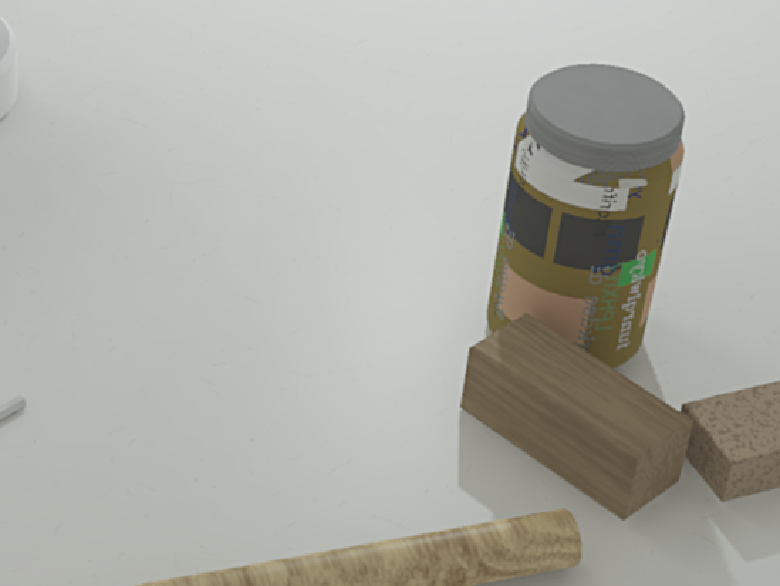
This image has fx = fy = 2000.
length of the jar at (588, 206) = 12.5cm
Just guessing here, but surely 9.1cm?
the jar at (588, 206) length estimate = 12.5cm
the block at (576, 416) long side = 10.8cm
